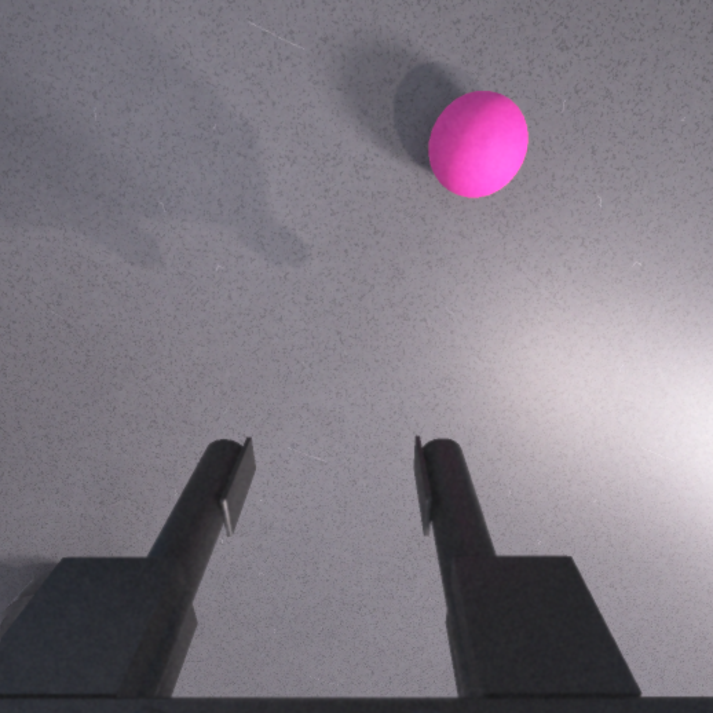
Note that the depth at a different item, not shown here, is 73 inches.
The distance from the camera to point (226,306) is 8 inches.
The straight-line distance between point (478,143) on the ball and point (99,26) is 5.9 inches.
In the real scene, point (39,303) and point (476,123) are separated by 8.2 inches, point to point.
